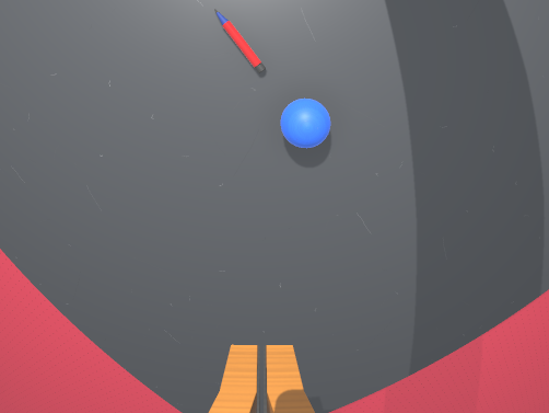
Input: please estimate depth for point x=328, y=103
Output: 420 mm
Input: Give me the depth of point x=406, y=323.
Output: 555 mm
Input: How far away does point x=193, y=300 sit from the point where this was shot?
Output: 537 mm
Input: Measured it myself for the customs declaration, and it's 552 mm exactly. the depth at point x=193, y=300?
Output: 552 mm
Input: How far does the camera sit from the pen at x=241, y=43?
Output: 393 mm
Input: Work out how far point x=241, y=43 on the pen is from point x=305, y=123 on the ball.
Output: 124 mm
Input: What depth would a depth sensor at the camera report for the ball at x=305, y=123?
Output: 385 mm
